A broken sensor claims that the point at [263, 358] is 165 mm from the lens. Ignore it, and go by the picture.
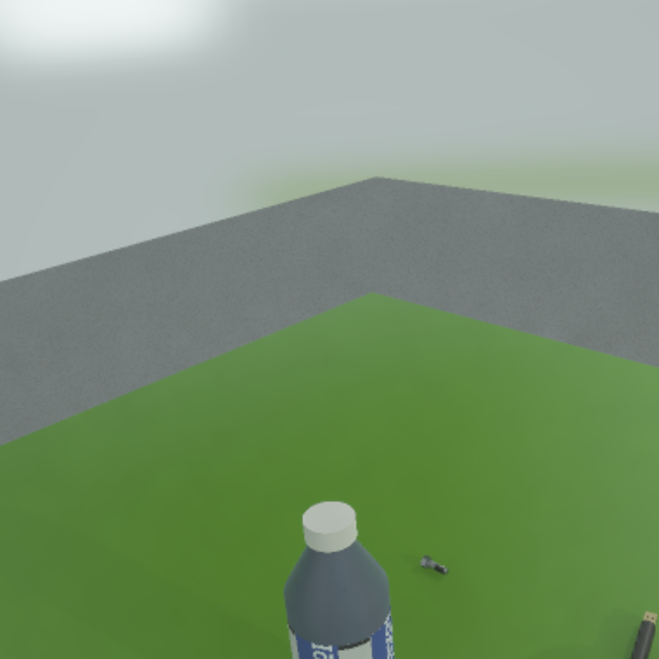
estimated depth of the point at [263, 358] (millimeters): 1052
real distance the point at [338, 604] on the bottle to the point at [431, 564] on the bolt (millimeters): 215
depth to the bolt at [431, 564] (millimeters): 621
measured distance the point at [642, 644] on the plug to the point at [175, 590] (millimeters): 361
